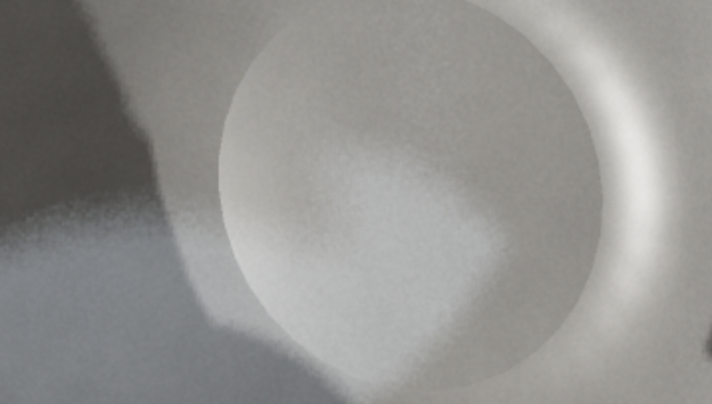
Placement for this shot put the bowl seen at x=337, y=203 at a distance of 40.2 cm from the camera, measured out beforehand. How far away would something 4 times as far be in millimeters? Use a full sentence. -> Going by the figure you gave, it's 1608 mm.
